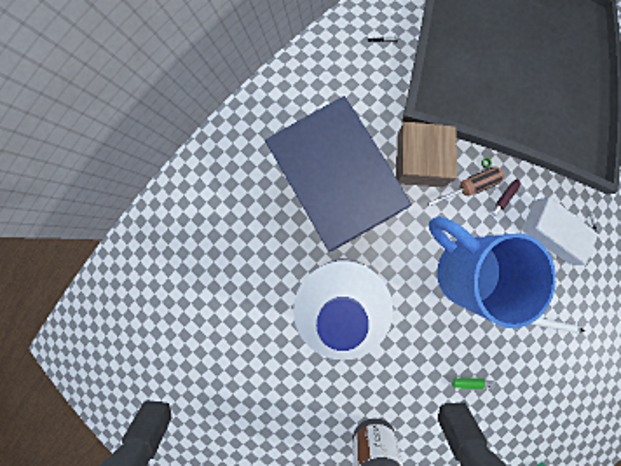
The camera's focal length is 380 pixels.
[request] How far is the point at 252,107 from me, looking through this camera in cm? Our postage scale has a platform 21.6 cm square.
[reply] 38.3 cm
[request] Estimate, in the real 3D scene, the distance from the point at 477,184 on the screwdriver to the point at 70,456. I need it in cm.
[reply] 180.8 cm
